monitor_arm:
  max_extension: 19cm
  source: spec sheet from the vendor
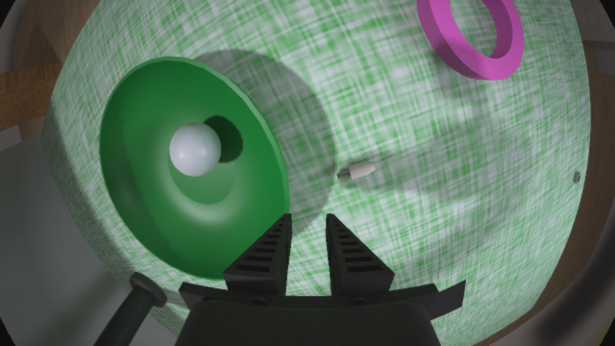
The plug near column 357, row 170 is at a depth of 16.7cm.
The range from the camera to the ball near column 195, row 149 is 13.5cm.
